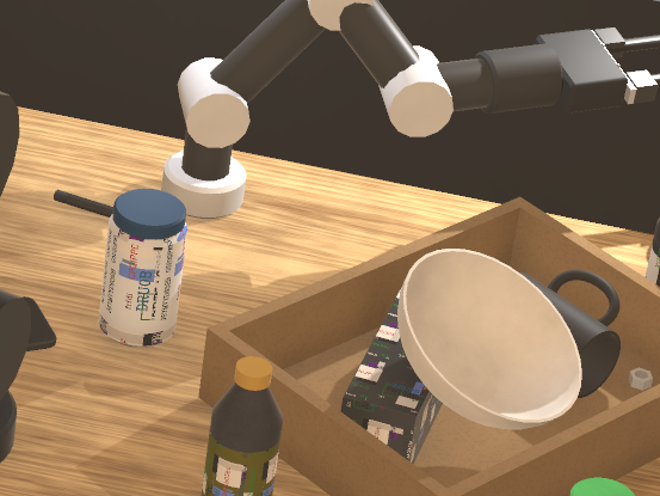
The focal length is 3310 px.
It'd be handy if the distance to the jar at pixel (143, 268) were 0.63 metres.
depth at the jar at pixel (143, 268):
2.95 metres
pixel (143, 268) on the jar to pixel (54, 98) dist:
0.54 metres
